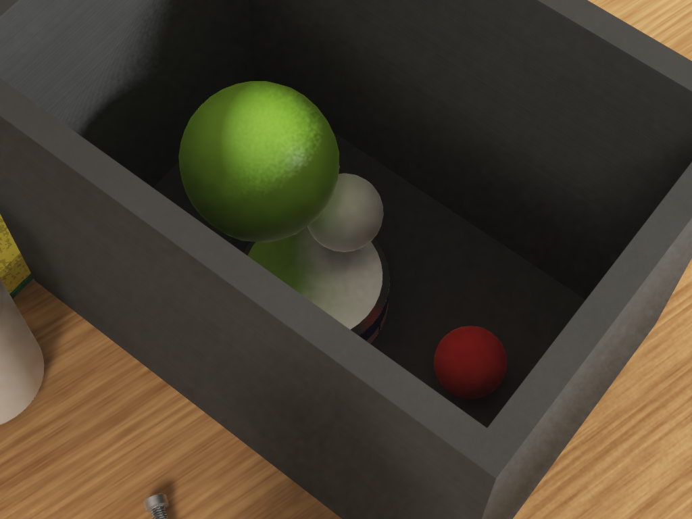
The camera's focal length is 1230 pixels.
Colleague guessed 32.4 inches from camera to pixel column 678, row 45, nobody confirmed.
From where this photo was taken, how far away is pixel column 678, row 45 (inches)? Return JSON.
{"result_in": 31.3}
